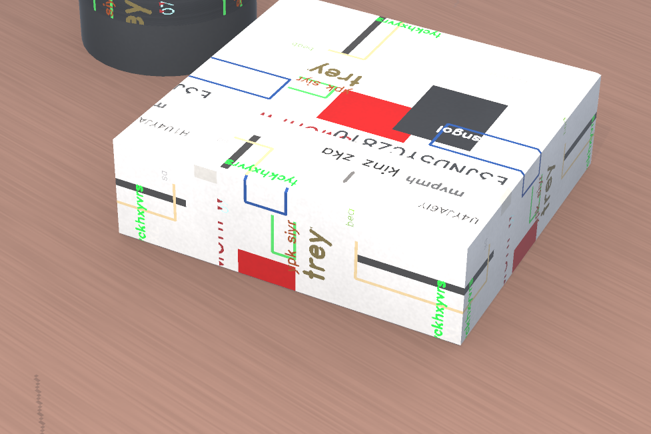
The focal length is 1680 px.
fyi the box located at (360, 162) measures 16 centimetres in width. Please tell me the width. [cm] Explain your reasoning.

True span = 16.0 cm (as stated)
Answer: 16.0 cm
